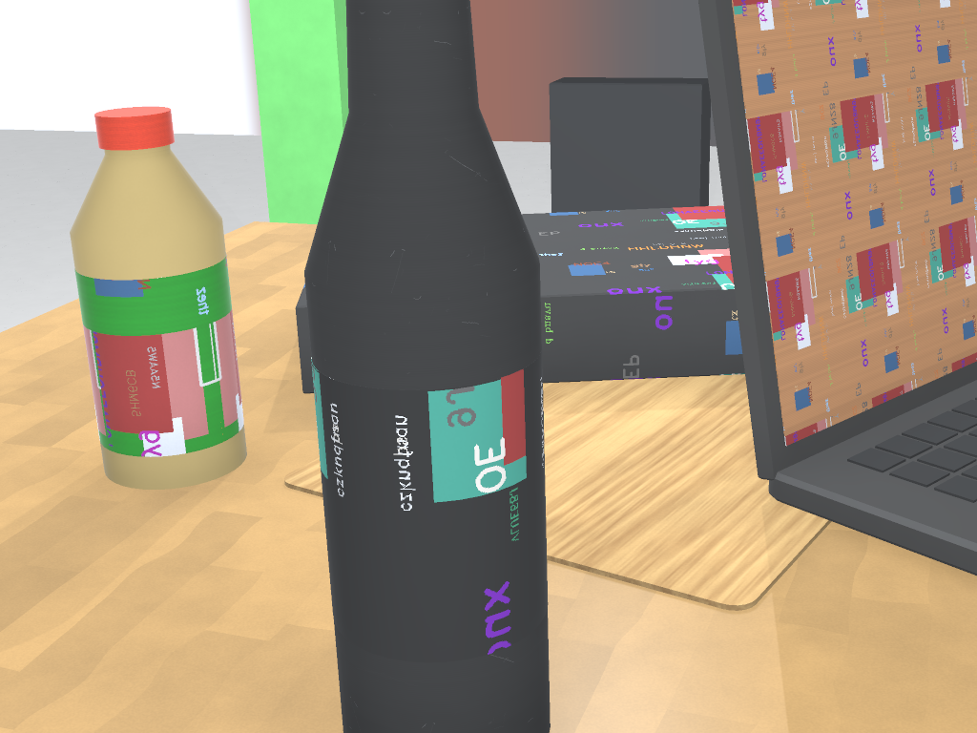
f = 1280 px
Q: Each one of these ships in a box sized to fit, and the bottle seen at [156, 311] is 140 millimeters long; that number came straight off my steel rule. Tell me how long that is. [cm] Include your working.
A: Physical size ≈ 14.0 cm (your figure)
Answer: 14.0 cm
